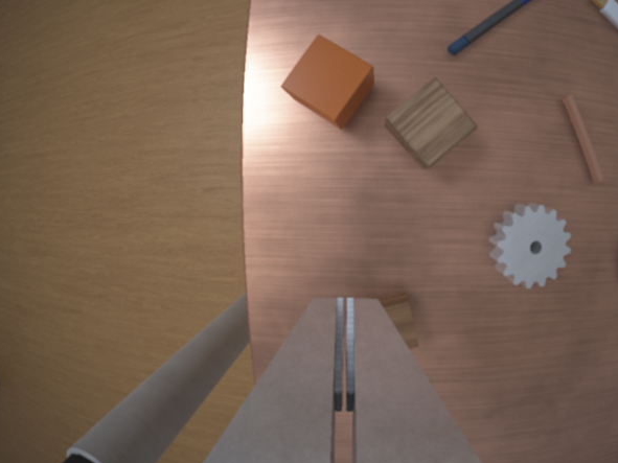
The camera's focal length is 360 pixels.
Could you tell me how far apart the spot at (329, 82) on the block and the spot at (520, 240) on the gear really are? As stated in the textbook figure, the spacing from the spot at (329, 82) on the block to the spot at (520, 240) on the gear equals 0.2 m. 0.2 m
